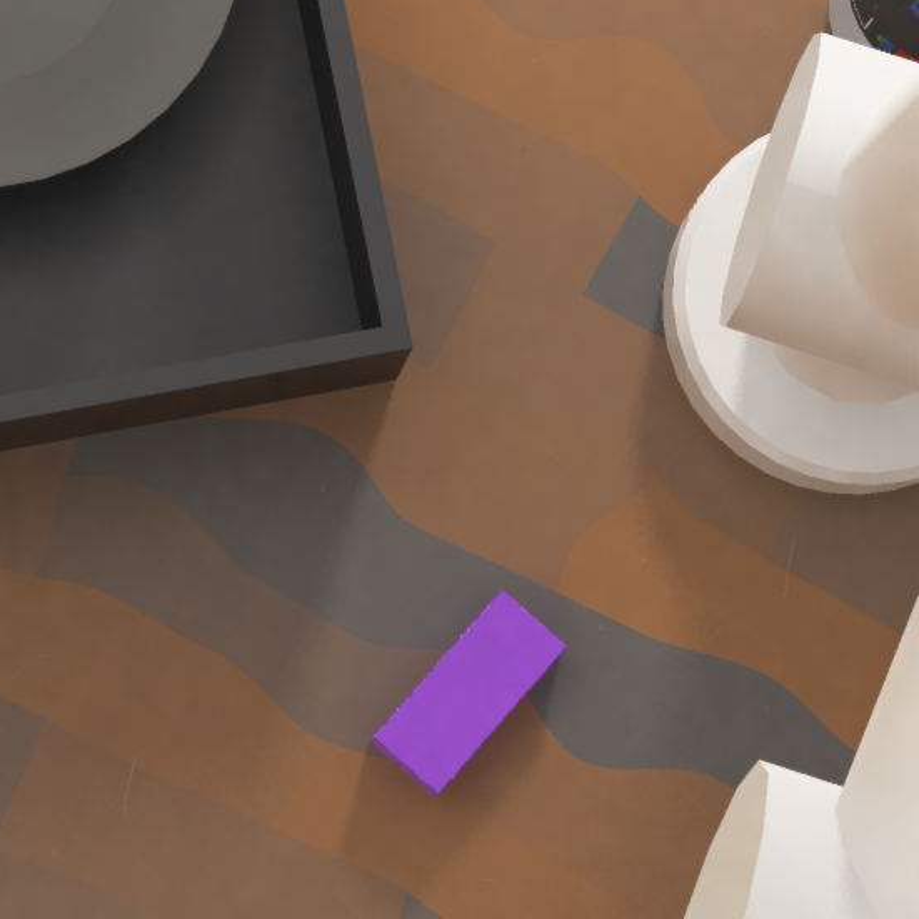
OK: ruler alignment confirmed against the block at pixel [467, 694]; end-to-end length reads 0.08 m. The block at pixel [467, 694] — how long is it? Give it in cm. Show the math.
True span = 8.0 cm (from the question)
So the length is 8.0 cm.
